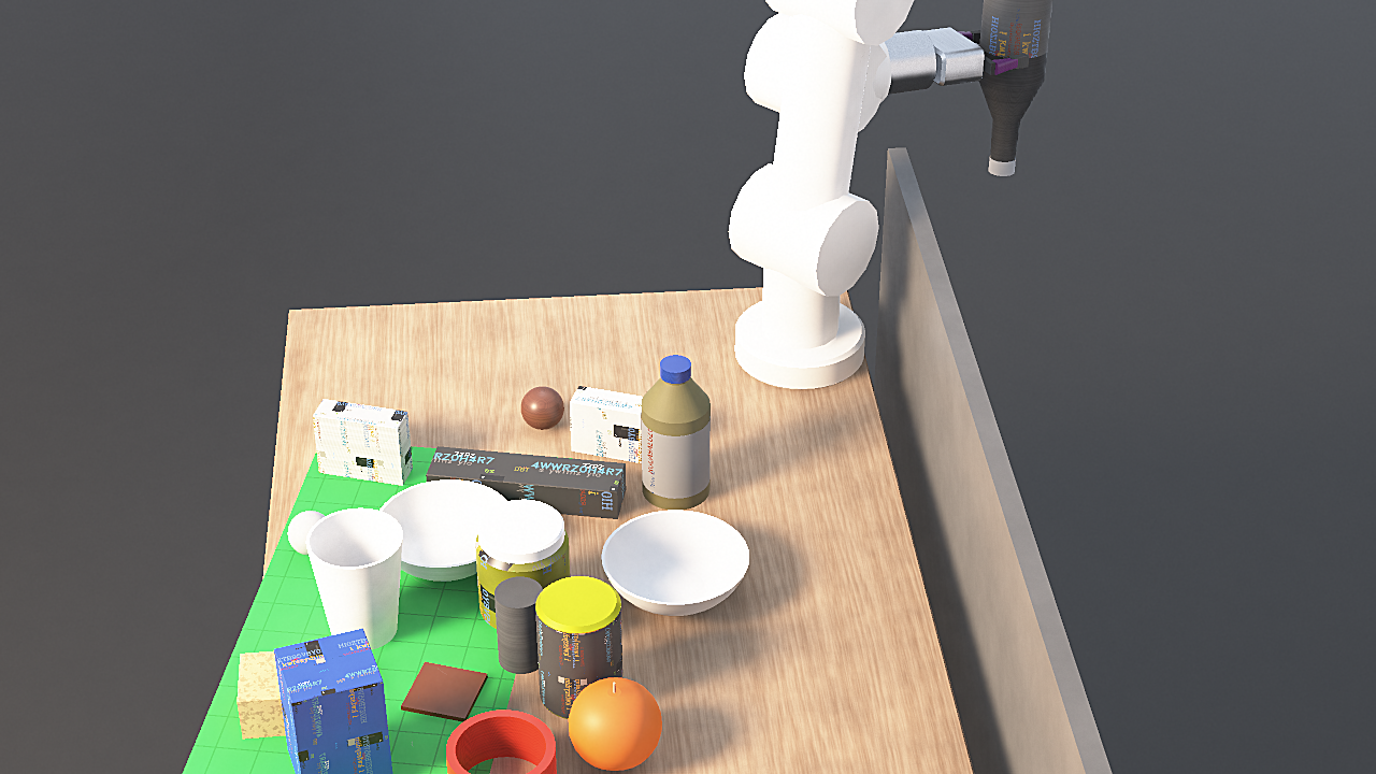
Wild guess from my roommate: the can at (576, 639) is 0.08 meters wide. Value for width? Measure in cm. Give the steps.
Distance from the camera ≈ 198.5 cm
Opposite edges: (538, 648), (621, 645)
Apparent size = √((621 - 538)² + (648 - 645)²) = 83 px
Focal length ≈ 2300 px
Physical size = distance from the camera × apparent size / focal length = 198.5 × 83 / 2300 = 7.2 cm
